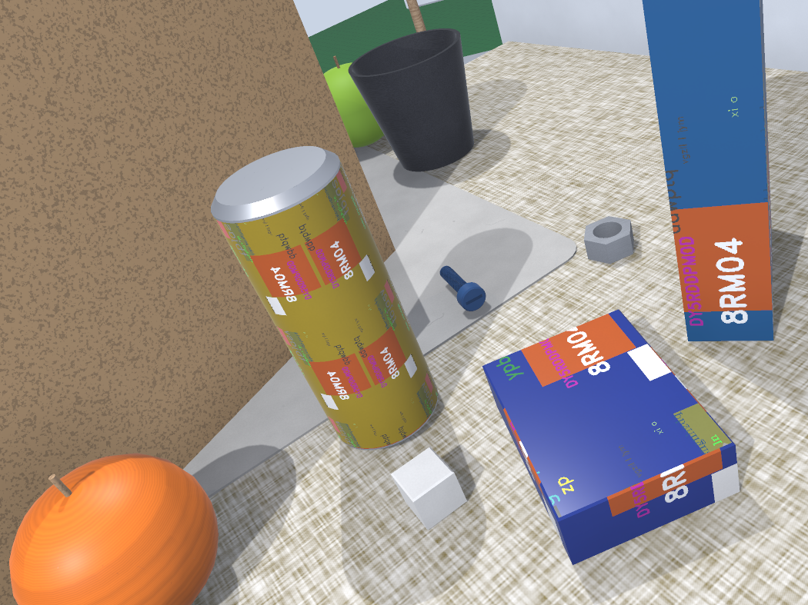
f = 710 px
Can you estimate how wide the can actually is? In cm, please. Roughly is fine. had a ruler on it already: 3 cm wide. 3
